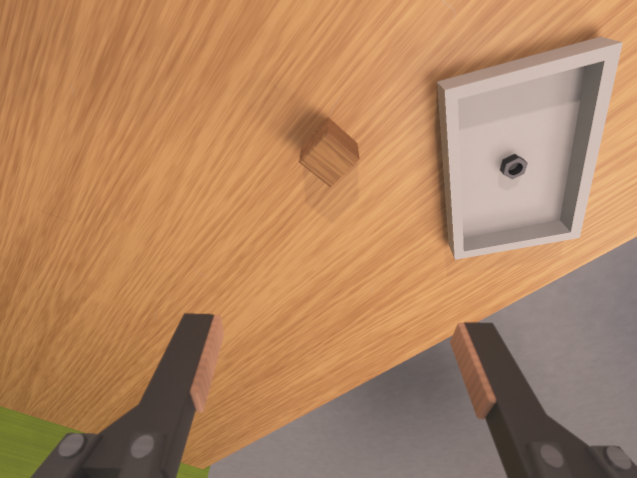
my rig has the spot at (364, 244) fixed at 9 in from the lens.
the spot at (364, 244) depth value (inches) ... 9
